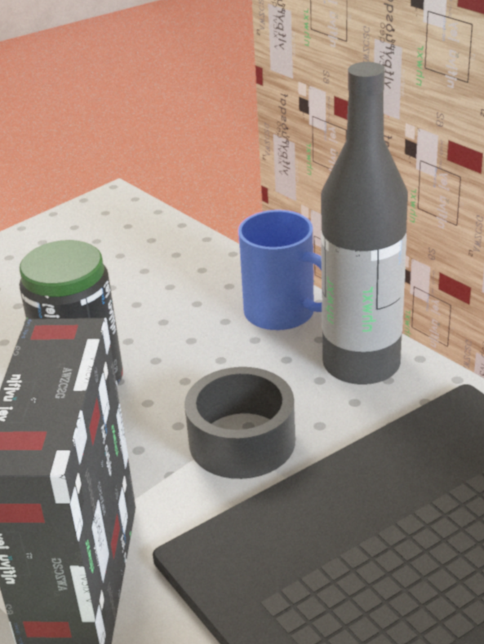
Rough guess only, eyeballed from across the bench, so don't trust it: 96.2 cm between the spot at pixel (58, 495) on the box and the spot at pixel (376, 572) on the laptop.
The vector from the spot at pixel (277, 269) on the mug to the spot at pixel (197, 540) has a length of 31 cm.
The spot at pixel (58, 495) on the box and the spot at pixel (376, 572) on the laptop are 28 cm apart.
